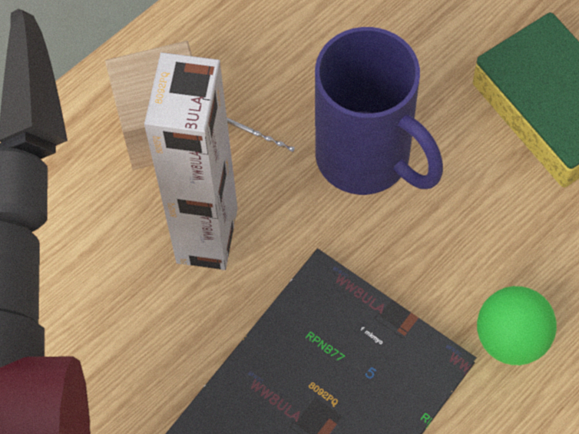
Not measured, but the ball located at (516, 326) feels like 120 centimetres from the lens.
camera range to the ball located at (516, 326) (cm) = 91.9
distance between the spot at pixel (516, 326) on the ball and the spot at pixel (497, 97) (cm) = 19
